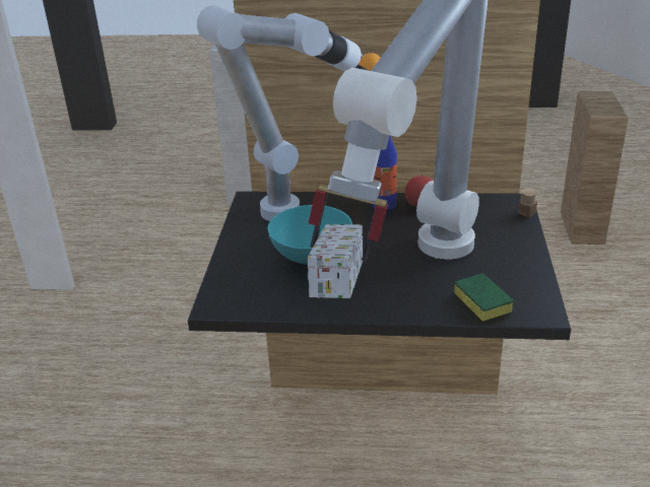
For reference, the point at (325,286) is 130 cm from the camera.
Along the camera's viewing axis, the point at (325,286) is 130 cm out.
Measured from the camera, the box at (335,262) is 129 cm away.
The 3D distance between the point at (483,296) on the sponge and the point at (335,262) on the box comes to 43 cm.
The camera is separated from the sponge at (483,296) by 157 cm.
